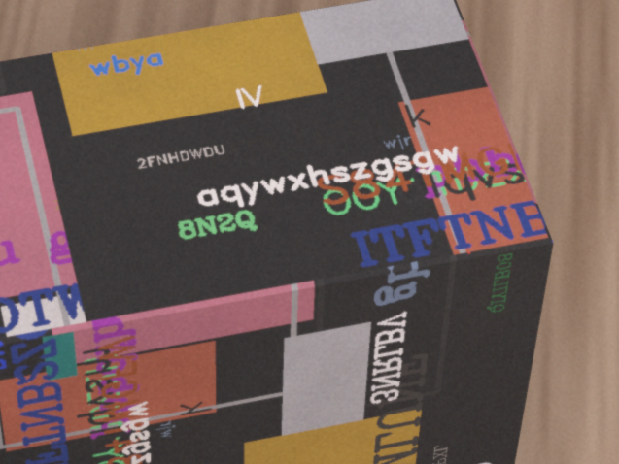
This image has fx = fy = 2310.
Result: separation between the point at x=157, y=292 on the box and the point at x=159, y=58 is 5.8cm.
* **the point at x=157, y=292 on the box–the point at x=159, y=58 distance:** 5.8cm
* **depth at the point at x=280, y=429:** 45.7cm
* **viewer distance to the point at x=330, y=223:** 43.1cm
